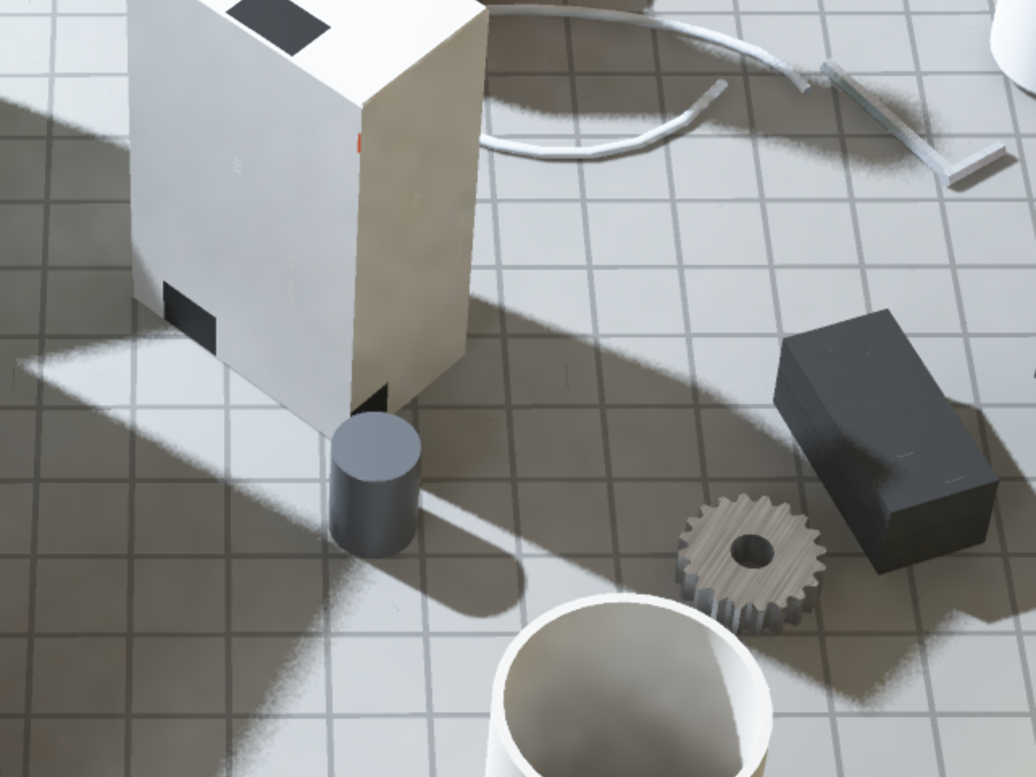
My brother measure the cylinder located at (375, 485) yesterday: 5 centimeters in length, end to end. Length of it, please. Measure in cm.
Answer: 5 centimetres
